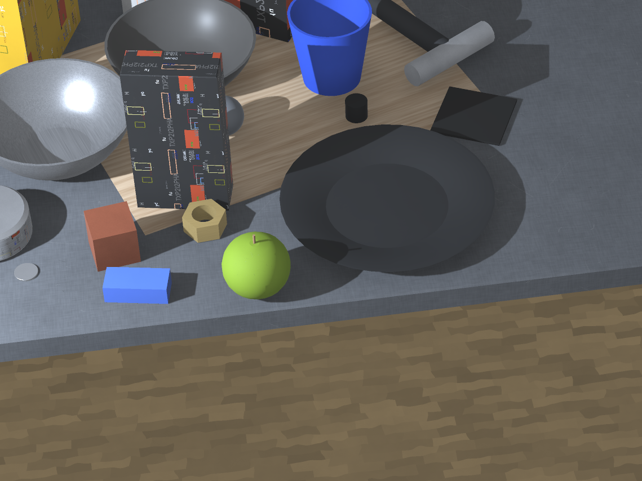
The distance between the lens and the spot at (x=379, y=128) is 2.03m.
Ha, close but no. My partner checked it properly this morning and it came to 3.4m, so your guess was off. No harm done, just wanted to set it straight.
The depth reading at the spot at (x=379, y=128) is 3.4m.
